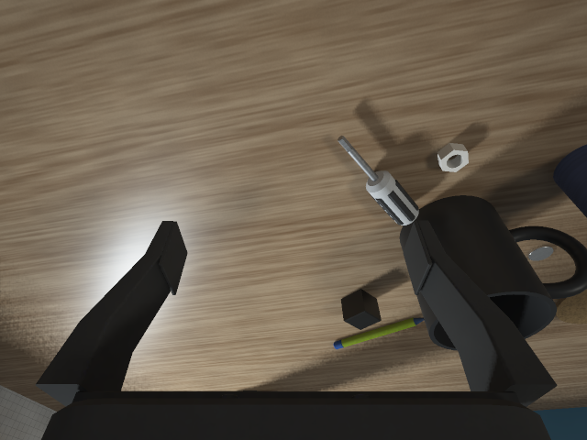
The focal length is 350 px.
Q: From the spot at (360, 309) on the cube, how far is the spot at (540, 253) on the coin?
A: 160 mm
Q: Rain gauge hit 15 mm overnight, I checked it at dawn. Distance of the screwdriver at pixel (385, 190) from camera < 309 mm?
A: Yes
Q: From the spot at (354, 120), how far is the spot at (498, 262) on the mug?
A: 121 mm
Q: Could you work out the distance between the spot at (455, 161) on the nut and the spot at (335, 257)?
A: 122 mm
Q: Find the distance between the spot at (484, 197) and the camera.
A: 252 mm
